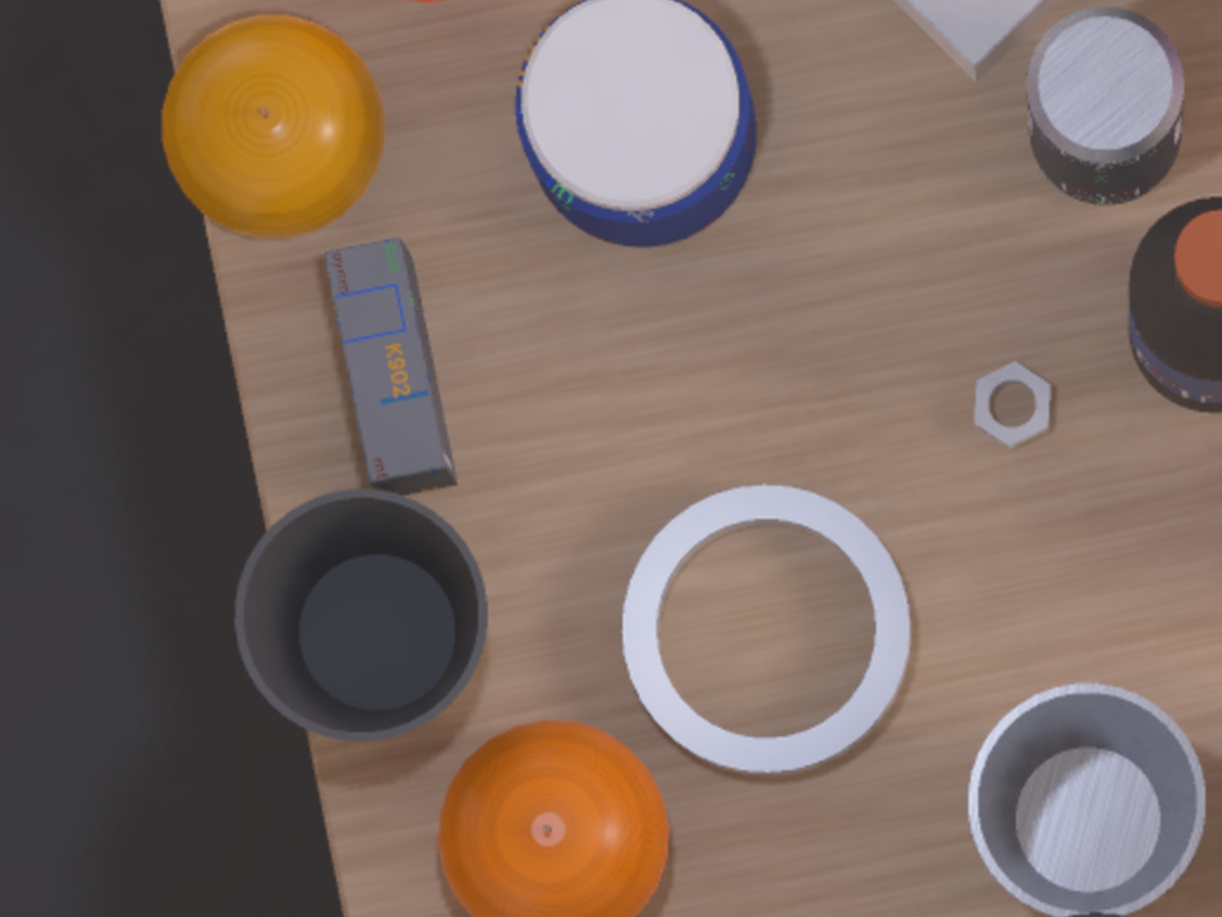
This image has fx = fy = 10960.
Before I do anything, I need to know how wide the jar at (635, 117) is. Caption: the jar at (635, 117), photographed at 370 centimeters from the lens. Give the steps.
Depth ≈ 370.0 cm, as given
Edge pixels: (533, 170), (740, 66)
Span in pixels = √((740 − 533)² + (170 − 66)²) = 232 px
Physical span = depth × span in pixels ÷ focal length = 370.0 × 232 ÷ 10960 = 7.8 cm
